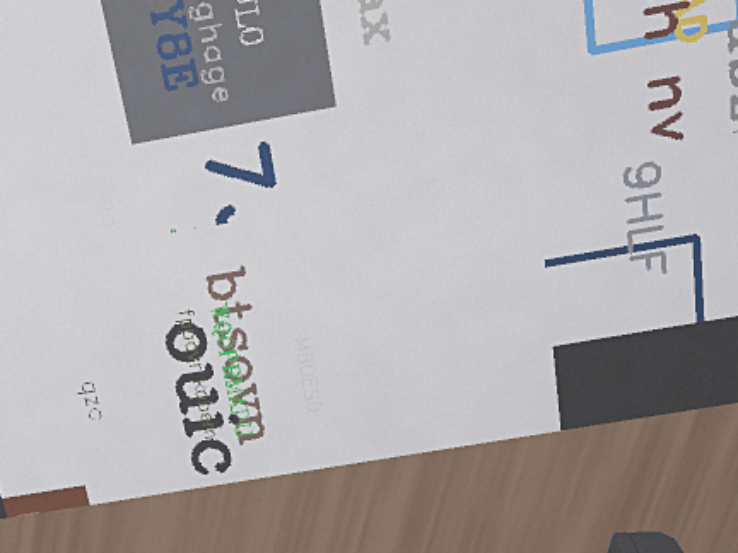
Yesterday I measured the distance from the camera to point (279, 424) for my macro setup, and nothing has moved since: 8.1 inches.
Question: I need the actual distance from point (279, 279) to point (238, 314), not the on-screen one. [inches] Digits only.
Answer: 0.6

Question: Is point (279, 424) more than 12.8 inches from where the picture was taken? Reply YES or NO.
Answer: NO.

